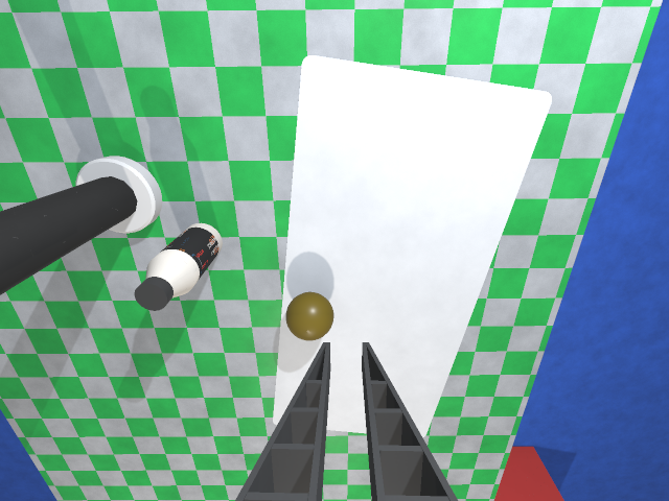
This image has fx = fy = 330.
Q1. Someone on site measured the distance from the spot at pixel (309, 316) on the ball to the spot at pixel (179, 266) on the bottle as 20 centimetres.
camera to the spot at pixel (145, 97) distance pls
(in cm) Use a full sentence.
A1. The scene depth at the spot at pixel (145, 97) is 44 centimetres.

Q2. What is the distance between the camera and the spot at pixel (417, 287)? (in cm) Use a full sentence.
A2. In camera coordinates, the spot at pixel (417, 287) has a depth of 57 centimetres.

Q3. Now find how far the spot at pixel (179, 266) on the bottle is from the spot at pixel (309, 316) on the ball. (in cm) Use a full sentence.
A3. As the crow flies, the spot at pixel (309, 316) on the ball to the spot at pixel (179, 266) on the bottle is 20 centimetres.

